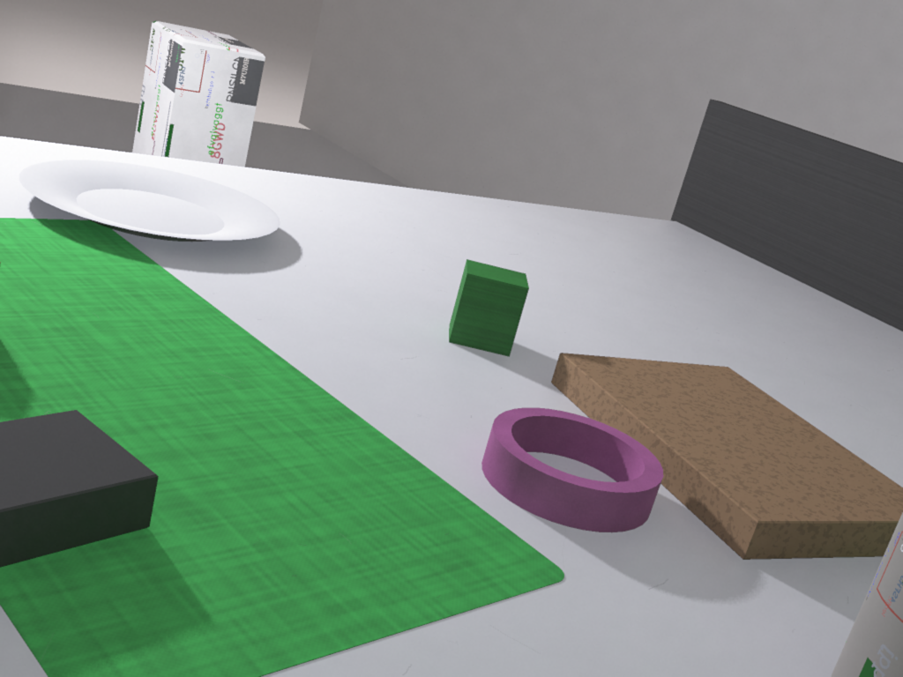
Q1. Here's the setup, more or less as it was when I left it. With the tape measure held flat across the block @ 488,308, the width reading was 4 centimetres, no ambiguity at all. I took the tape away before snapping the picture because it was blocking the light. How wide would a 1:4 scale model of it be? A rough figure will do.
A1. 1 centimetre

